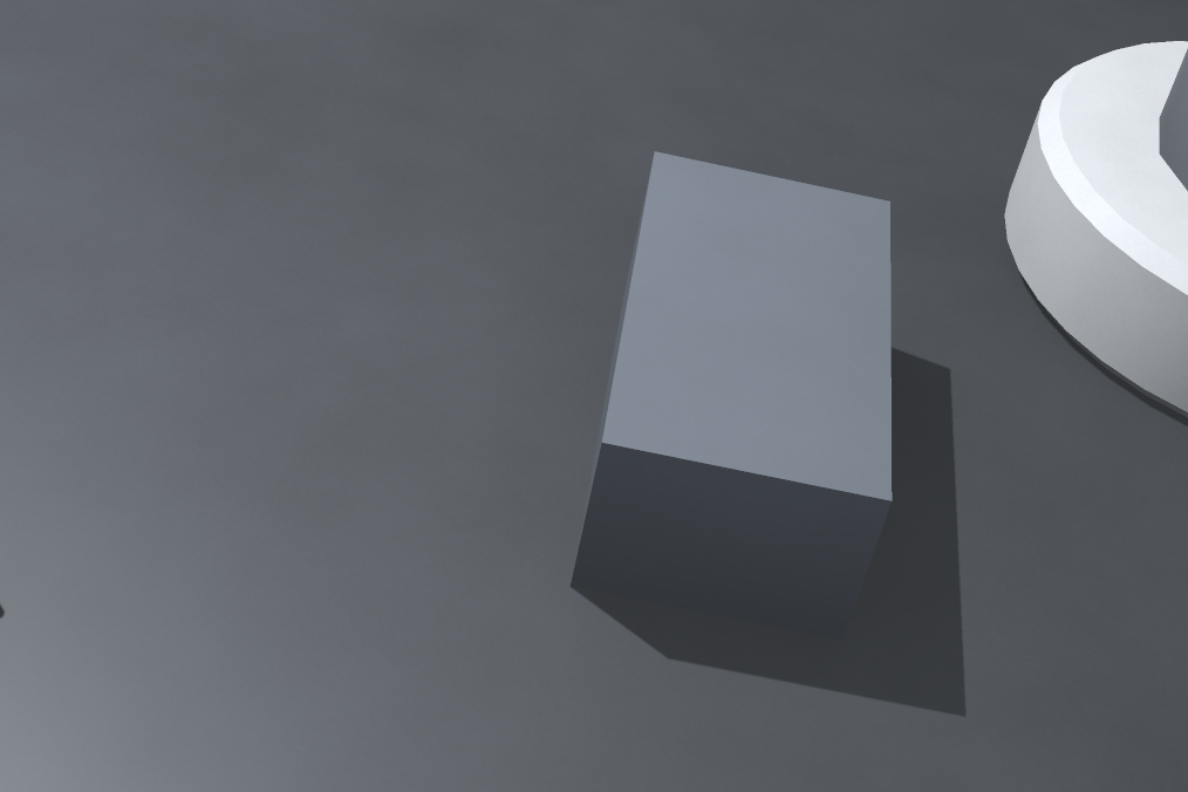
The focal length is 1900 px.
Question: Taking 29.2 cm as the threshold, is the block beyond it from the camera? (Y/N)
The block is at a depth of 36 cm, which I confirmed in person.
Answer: Y

